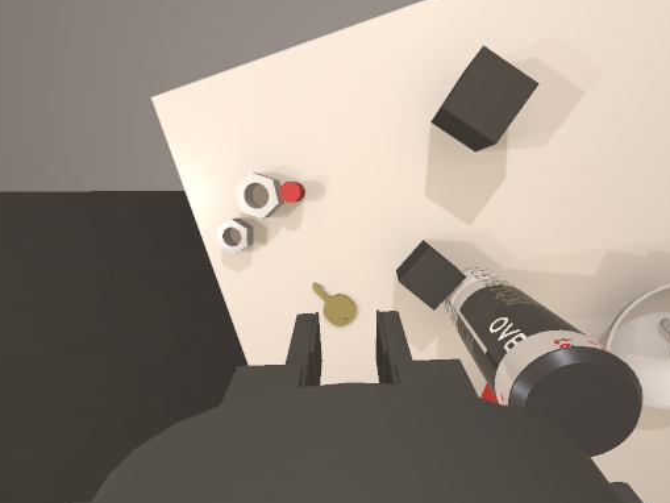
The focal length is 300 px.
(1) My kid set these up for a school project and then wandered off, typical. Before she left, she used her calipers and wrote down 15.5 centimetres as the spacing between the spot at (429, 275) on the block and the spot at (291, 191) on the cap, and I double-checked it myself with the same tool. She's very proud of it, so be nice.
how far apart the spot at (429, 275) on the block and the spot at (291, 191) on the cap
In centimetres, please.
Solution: 15.5 centimetres
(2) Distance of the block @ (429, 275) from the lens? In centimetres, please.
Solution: 26.9 centimetres
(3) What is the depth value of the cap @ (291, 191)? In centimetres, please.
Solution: 29.2 centimetres
